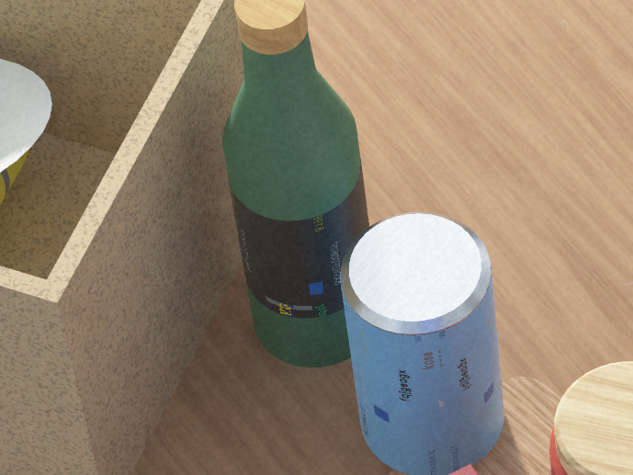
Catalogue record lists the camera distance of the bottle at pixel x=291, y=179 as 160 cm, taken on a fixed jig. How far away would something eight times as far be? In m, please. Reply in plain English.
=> That would be 12.8 metres.
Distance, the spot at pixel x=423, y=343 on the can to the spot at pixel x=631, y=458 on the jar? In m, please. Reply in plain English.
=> The straight-line distance between the spot at pixel x=423, y=343 on the can and the spot at pixel x=631, y=458 on the jar is 0.11 metres.
